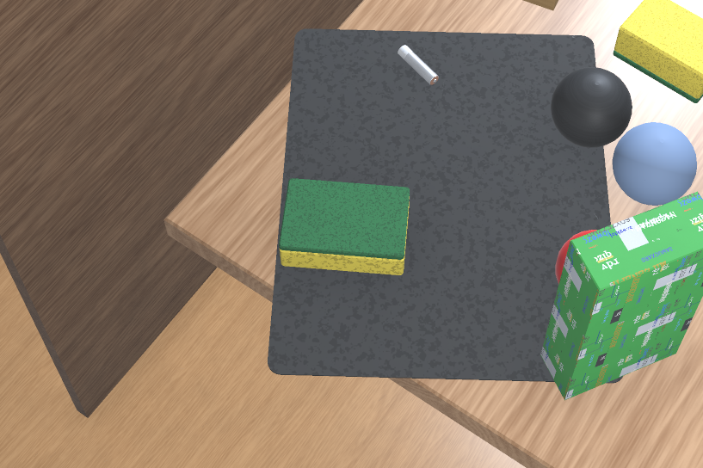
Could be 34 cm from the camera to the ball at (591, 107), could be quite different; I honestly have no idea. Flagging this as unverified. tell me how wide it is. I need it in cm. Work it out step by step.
Depth ≈ 103.1 cm
Endpoints: (551, 107), (632, 107)
Size in pixels = 632 - 551 = 81 px
Focal length ≈ 1270 px
Physical size = depth × size in pixels / focal length = 103.1 × 81 / 1270 = 6.6 cm
